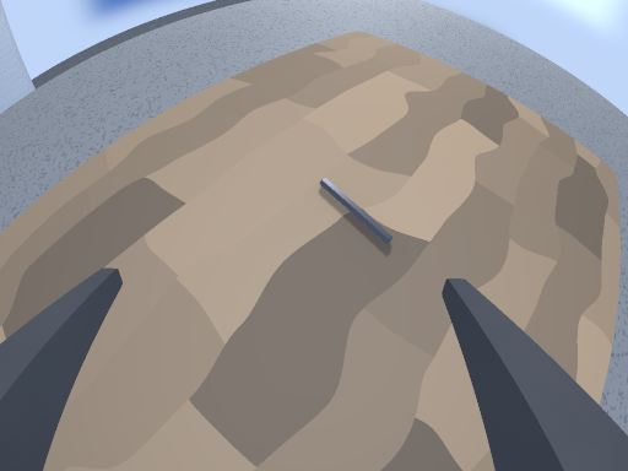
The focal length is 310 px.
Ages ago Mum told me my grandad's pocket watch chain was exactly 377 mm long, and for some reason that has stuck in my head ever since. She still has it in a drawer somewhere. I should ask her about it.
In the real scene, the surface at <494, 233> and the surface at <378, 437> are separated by 141 mm, point to point.
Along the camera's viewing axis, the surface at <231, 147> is 211 mm out.
